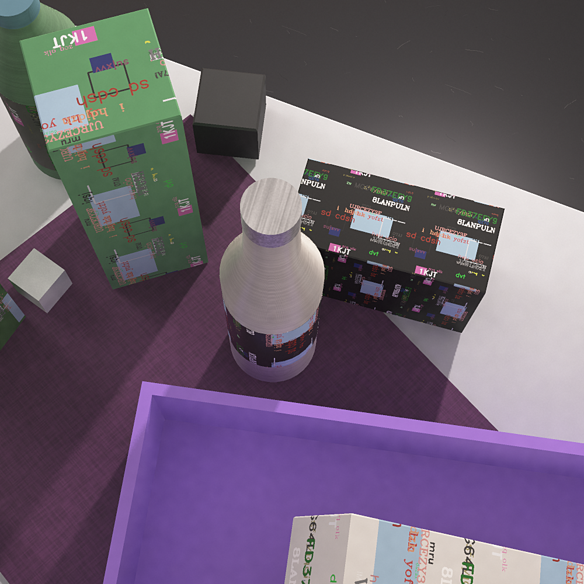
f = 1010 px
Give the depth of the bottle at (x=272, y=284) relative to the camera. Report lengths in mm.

539

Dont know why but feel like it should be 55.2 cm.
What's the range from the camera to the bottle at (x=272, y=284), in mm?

539

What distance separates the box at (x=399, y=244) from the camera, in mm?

636

